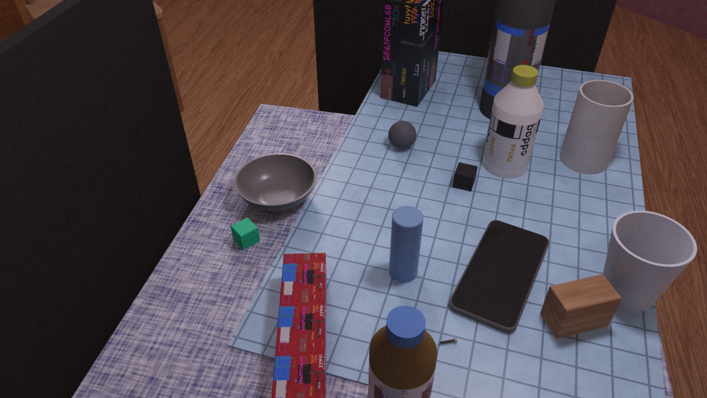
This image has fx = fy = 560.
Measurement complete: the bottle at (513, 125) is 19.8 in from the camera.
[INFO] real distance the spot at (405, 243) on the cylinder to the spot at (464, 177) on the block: 5.2 in
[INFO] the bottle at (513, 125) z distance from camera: 19.8 in
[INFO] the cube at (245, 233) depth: 18.4 in
